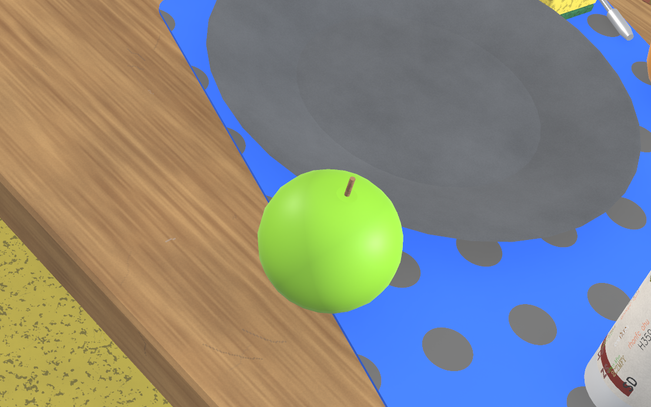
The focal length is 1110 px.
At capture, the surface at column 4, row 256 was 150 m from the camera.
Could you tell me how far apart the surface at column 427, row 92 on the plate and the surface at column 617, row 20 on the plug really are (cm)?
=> 18.1 cm
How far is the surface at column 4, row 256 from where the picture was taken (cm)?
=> Roughly 149.2 cm. The 150 m figure must have the wrong number or unit.
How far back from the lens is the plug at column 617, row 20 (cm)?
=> 74.7 cm
